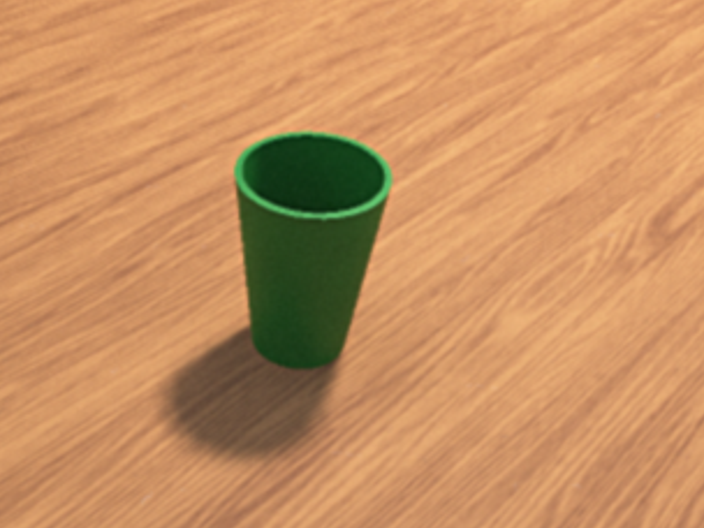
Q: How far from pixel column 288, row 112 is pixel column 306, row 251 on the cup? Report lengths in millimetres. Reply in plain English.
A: The distance from pixel column 306, row 251 on the cup to pixel column 288, row 112 is 262mm.
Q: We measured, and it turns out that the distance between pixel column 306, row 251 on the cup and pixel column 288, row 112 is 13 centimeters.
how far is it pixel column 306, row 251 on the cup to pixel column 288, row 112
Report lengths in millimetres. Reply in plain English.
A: Measured point to point, pixel column 306, row 251 on the cup and pixel column 288, row 112 are 130mm apart.
